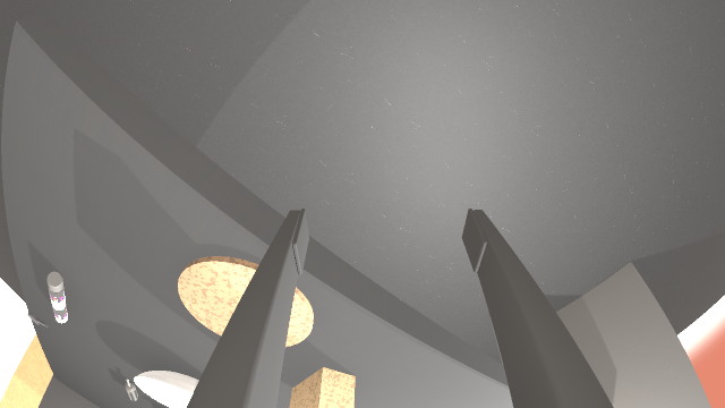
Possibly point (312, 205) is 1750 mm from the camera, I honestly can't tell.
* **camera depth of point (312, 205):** 1224 mm
